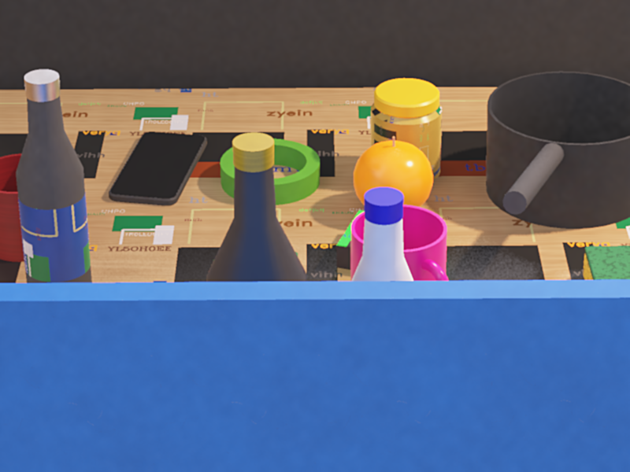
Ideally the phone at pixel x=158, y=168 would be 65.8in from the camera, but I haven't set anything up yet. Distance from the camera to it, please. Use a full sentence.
Seen from the camera, the phone at pixel x=158, y=168 lies at a depth of 76.3in.
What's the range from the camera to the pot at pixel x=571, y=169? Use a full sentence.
The distance between the lens and the pot at pixel x=571, y=169 is 71in.
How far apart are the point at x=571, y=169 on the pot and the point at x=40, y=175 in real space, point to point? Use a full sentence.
The 3D distance between the point at x=571, y=169 on the pot and the point at x=40, y=175 comes to 20.6in.
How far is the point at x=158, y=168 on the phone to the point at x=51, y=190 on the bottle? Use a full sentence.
The distance from the point at x=158, y=168 on the phone to the point at x=51, y=190 on the bottle is 12.4in.
